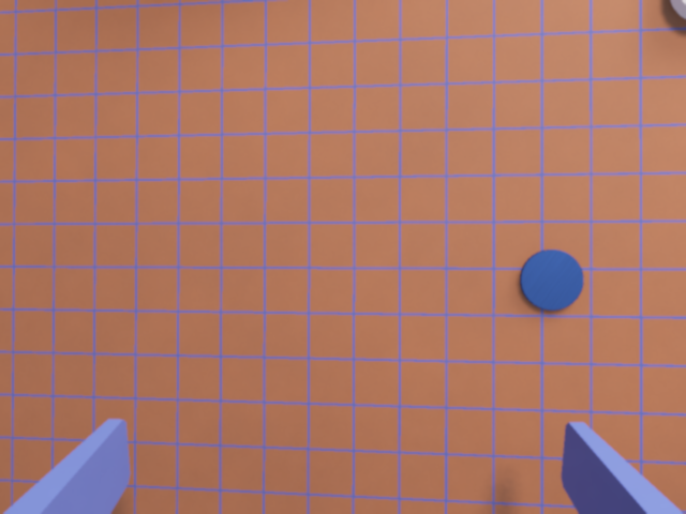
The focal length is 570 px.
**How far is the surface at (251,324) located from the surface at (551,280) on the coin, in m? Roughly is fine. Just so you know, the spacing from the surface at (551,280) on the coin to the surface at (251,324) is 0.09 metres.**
0.09 metres

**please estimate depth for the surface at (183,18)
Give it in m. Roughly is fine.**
0.18 metres

